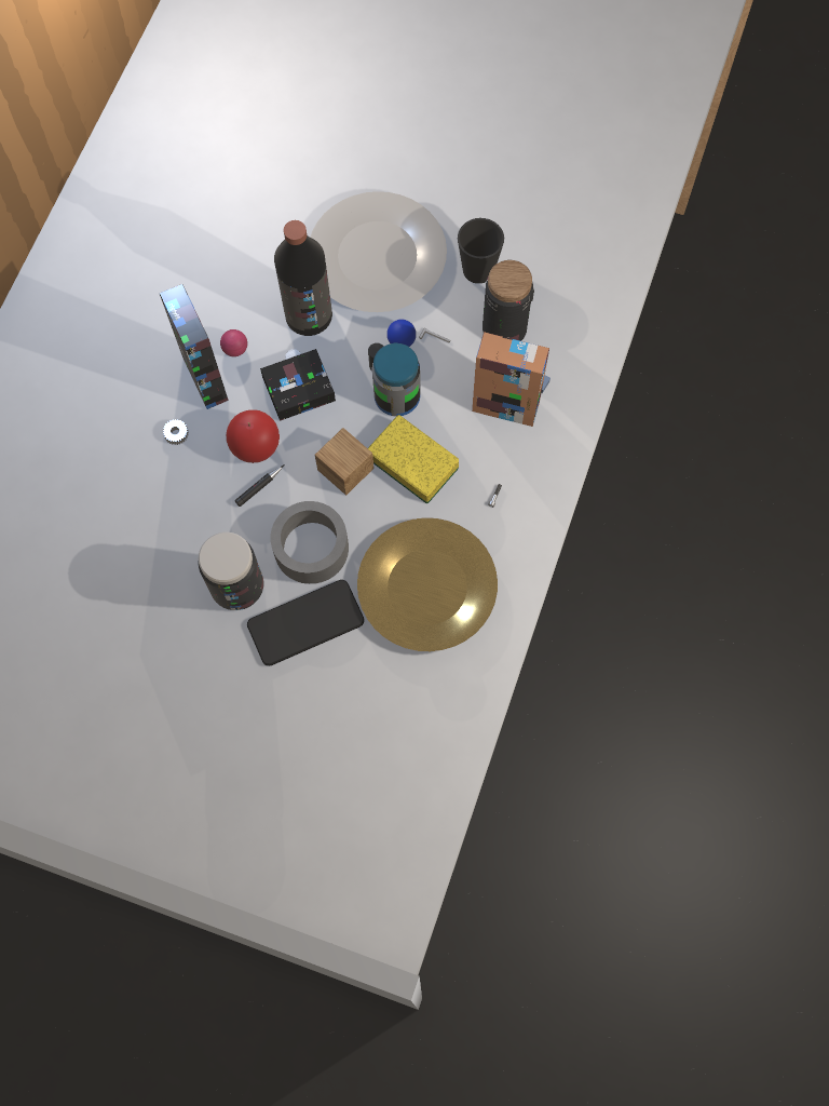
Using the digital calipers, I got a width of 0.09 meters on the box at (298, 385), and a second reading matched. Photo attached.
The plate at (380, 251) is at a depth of 2.06 meters.
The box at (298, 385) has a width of 0.09 meters.
